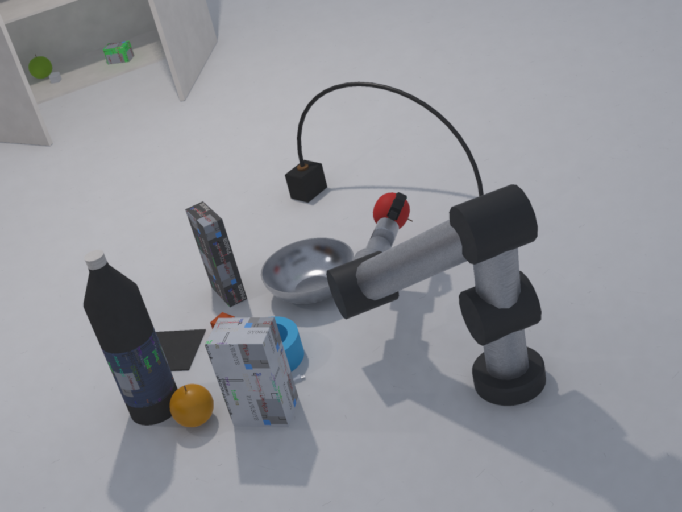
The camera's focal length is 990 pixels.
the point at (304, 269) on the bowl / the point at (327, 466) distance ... 0.51 meters
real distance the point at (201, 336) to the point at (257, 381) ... 0.31 meters
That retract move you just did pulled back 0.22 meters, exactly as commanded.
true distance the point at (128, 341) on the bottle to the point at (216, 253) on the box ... 0.31 meters
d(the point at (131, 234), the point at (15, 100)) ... 0.69 meters
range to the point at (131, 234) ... 2.15 meters
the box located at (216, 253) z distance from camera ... 1.79 meters
